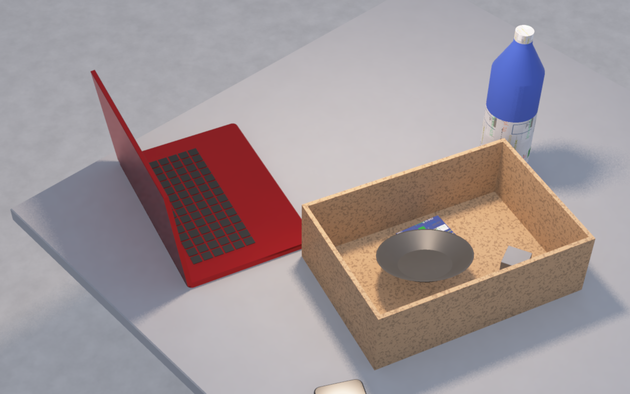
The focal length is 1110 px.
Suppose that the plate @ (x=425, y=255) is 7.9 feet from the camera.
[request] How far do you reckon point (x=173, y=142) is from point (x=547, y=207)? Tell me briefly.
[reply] 3 feet
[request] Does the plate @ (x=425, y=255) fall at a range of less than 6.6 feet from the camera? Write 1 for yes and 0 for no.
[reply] 0
